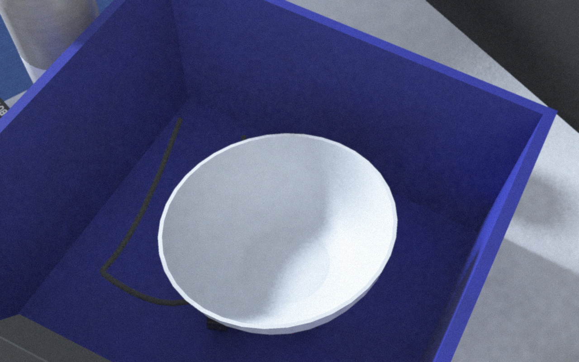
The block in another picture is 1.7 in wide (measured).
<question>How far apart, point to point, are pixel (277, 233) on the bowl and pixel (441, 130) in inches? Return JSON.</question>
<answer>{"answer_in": 7.5}</answer>
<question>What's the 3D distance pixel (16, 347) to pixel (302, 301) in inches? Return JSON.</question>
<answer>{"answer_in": 8.6}</answer>
